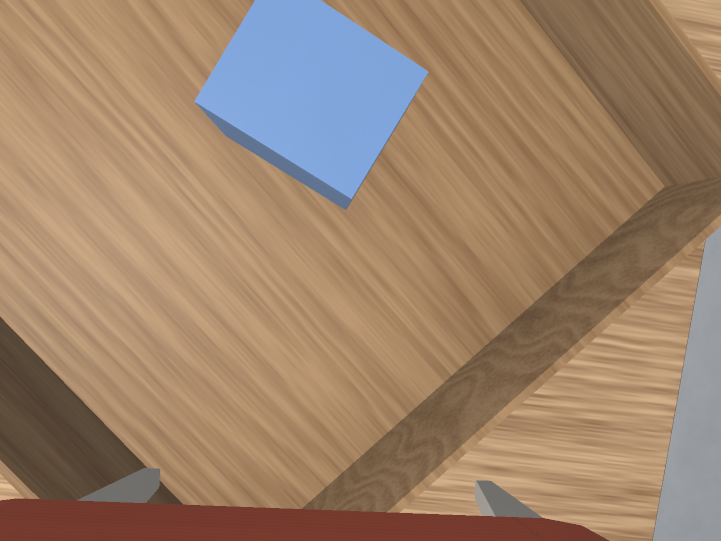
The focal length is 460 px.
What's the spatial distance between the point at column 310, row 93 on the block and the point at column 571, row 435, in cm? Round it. Around 15 cm
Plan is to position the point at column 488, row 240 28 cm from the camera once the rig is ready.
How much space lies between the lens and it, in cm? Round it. Around 16 cm
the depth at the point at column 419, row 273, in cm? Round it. Around 16 cm
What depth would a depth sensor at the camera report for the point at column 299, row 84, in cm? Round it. Around 12 cm
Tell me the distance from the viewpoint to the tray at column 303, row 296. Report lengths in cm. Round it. Around 16 cm
